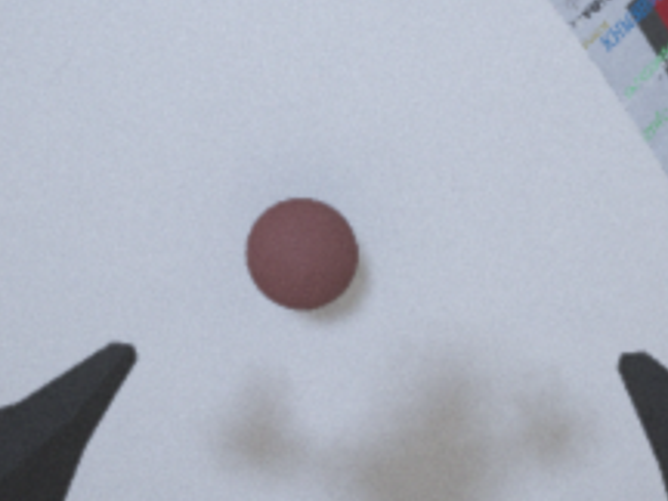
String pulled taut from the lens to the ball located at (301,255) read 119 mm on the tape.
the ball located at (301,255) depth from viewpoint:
119 mm
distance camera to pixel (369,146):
140 mm
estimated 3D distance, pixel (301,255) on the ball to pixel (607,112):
103 mm
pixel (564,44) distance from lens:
134 mm
